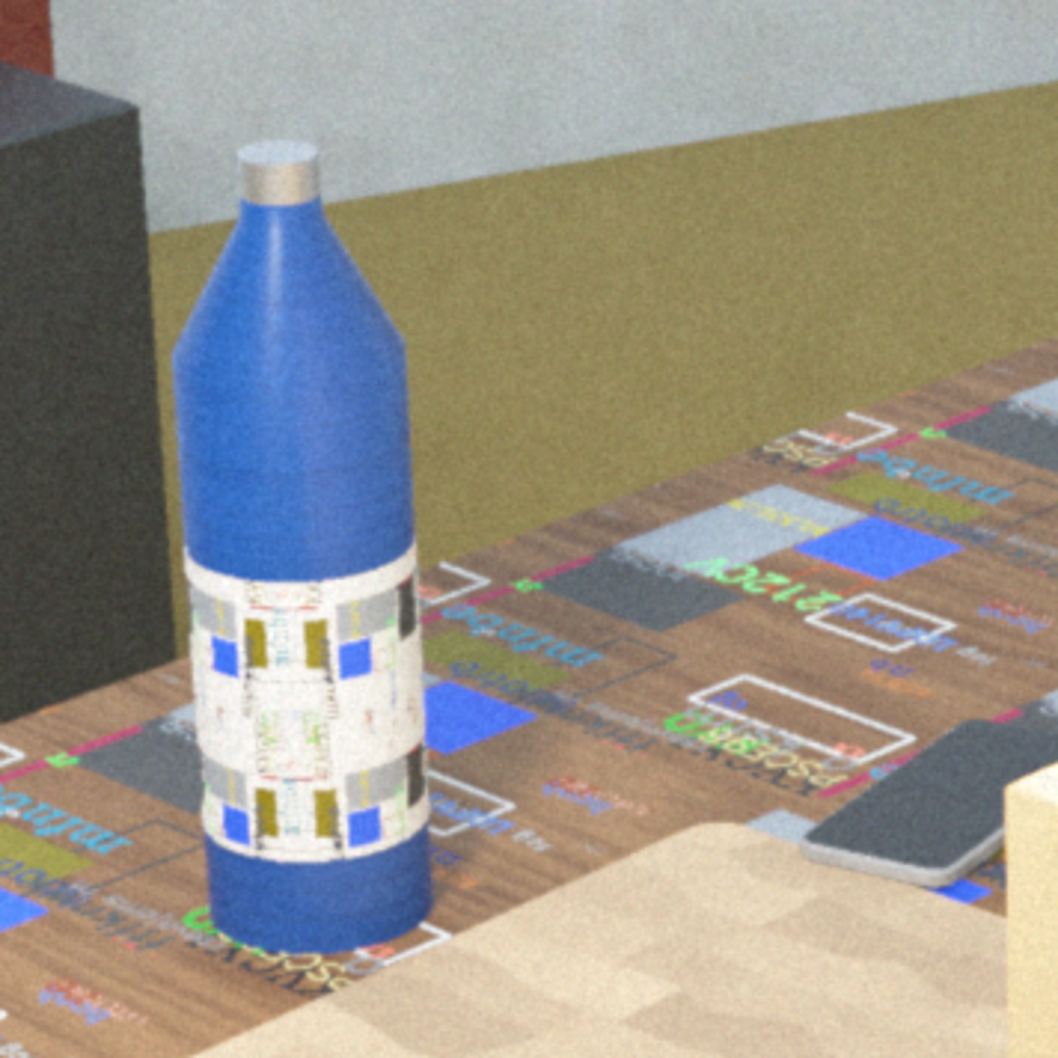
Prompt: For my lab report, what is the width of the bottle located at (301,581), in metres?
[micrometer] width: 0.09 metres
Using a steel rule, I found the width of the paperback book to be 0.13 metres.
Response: 0.09

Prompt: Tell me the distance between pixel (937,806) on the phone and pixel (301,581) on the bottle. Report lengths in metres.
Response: 0.31

